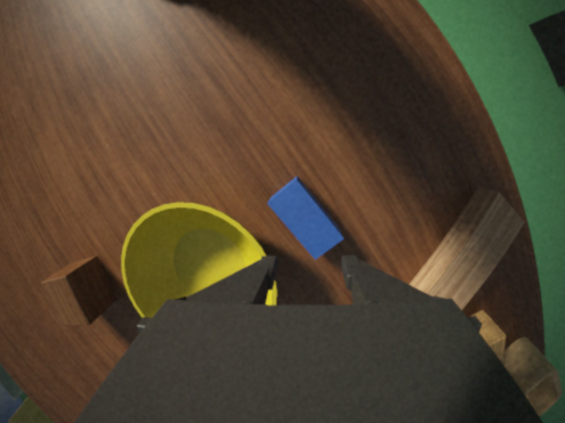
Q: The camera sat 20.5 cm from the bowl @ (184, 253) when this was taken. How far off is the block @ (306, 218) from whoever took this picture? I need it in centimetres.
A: ~17.1 cm
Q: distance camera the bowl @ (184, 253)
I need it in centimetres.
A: 20.5 cm
